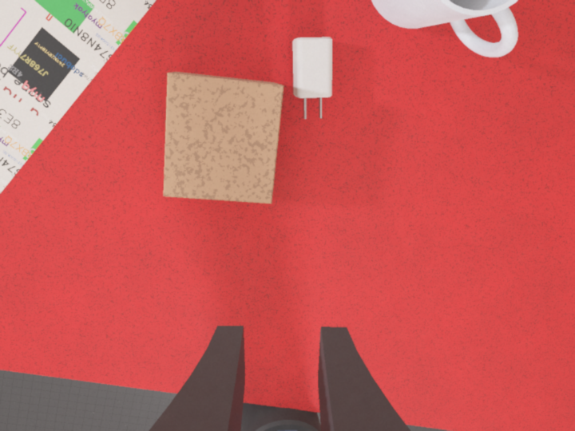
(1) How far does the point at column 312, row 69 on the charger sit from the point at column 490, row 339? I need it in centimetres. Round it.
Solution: 33 cm
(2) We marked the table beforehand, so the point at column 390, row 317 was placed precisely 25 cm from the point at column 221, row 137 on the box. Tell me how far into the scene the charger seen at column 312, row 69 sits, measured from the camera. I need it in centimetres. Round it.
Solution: 35 cm
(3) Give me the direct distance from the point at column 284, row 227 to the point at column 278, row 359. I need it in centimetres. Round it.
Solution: 13 cm
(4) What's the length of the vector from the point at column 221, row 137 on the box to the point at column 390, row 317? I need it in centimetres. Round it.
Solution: 25 cm
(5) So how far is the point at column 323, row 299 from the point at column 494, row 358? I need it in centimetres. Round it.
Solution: 20 cm
